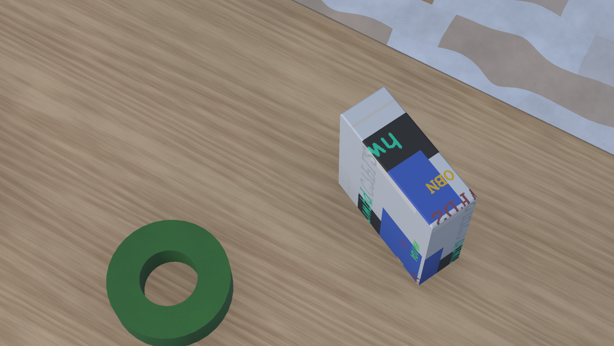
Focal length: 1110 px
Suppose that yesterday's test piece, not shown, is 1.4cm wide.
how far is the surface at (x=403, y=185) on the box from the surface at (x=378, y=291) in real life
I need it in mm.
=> 94 millimetres
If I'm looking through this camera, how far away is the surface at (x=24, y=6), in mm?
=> 701 millimetres
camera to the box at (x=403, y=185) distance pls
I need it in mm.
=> 550 millimetres
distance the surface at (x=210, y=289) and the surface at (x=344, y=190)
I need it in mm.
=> 101 millimetres
